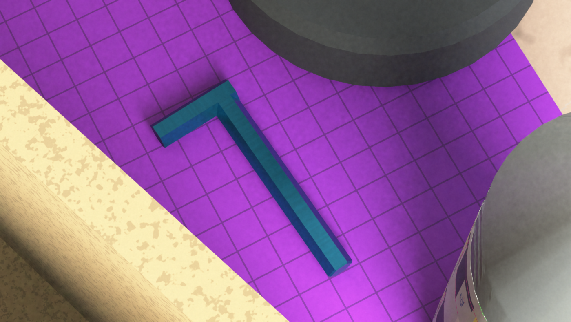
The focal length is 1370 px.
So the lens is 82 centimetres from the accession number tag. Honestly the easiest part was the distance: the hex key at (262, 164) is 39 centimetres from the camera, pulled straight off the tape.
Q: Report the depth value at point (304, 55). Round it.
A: 39 centimetres
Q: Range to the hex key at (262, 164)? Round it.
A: 39 centimetres
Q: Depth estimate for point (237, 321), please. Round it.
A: 19 centimetres
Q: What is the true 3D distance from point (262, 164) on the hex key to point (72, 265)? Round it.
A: 13 centimetres
